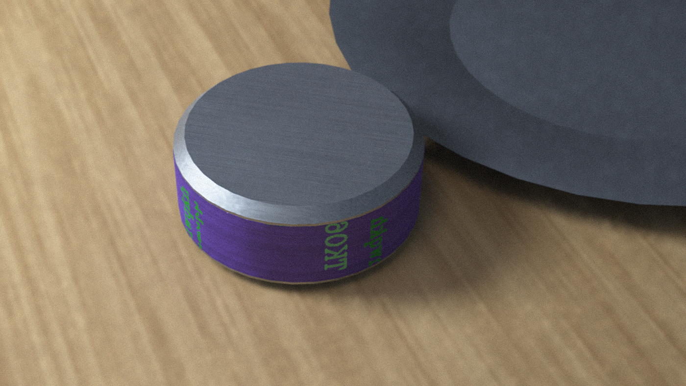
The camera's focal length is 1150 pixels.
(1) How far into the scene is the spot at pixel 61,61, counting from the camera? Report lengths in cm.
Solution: Roughly 47.1 cm from the viewpoint.
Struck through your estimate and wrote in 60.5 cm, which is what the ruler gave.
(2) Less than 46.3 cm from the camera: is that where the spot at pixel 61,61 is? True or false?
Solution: False.
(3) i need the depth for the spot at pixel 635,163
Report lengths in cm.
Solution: That's 53.1 cm.
